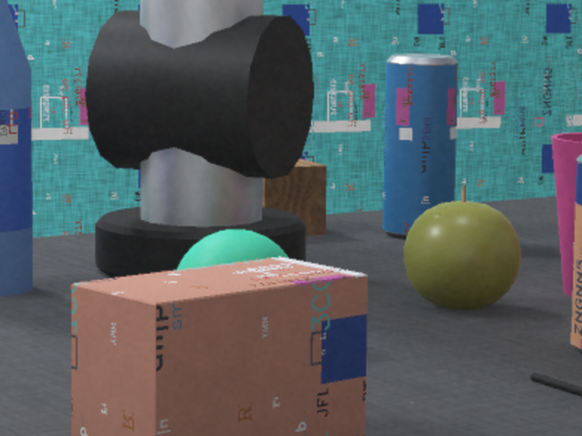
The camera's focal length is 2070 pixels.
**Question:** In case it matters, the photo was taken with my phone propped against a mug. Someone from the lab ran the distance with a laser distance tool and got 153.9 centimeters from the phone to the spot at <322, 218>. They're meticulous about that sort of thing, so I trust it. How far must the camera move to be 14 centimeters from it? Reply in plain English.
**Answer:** It works out to 139.9 centimeters.

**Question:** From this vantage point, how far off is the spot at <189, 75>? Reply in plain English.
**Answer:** The spot at <189, 75> is at a depth of 131.4 centimeters.

